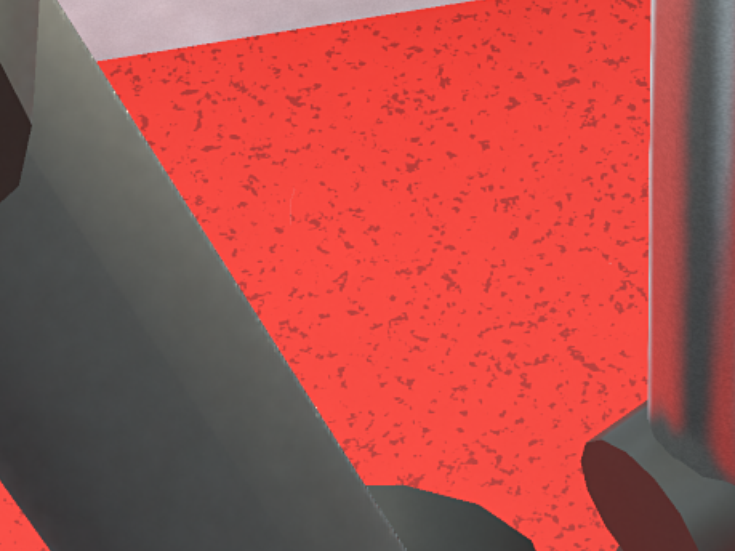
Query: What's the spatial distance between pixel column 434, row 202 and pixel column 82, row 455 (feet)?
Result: 1.6
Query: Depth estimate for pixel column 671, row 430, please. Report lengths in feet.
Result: 6.2
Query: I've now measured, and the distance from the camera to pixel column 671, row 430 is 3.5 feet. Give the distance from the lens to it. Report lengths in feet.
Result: 3.5
